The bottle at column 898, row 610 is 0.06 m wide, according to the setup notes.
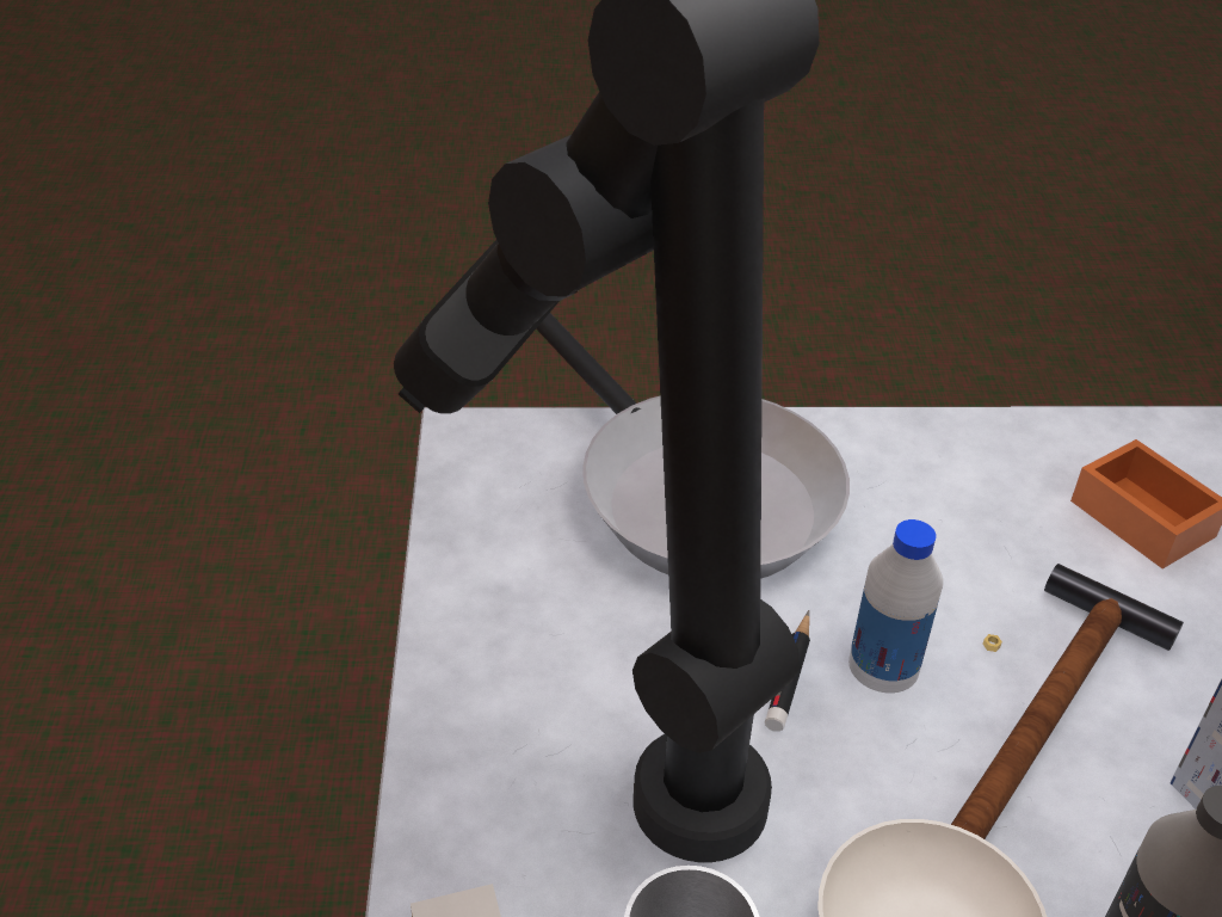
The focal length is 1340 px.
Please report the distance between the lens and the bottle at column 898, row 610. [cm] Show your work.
Actual size = 6.0 cm (from the question)
Opposite edges: (862, 596), (935, 615)
Size in pixels = √((935 − 862)² + (615 − 596)²) = 75 px
Depth = focal length × actual size ÷ size in pixels = 1340 × 6.0 ÷ 75 = 107.2 cm
